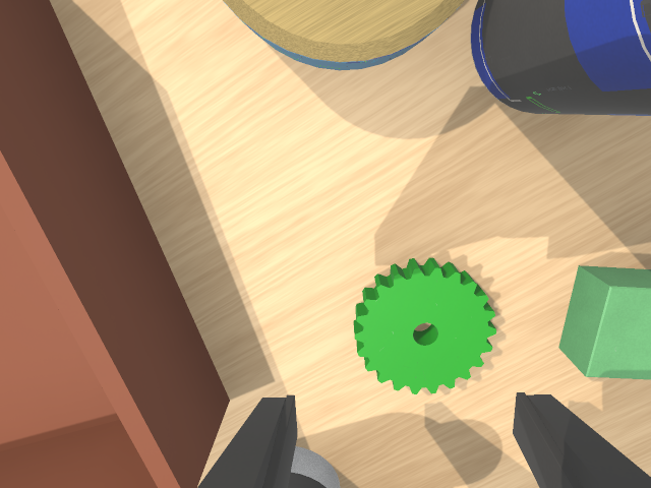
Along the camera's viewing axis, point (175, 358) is 6.2 in out.
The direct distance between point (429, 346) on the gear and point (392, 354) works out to 0.6 in.
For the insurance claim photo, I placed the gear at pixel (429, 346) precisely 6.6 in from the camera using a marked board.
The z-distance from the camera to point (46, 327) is 7.1 in.
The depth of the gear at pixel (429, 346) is 6.6 in.
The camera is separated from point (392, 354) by 6.7 in.
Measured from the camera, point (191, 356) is 6.7 in away.
